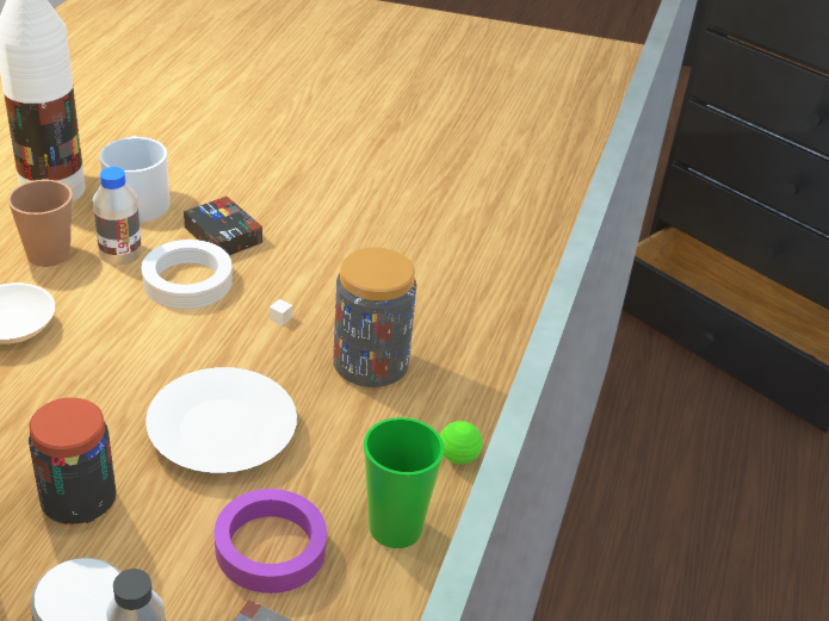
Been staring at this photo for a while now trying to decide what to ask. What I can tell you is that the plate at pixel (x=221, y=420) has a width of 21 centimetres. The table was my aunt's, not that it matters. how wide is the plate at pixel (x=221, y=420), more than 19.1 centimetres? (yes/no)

yes

